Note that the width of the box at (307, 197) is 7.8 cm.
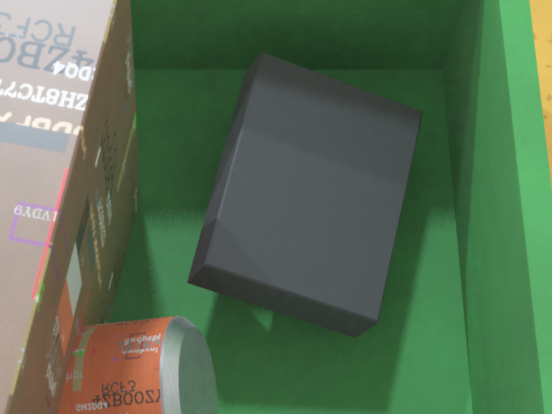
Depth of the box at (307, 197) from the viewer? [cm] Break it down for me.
Physical span = 7.8 cm (your figure)
Opposite edges: (217, 170), (399, 219)
Span in pixels = sqrt((399 - 217)^2 + (219 - 170)^2) = 188 px
Focal length ≈ 1570 px
Depth = focal length * physical span / span in pixels = 1570 * 7.8 / 188 = 65.1 cm
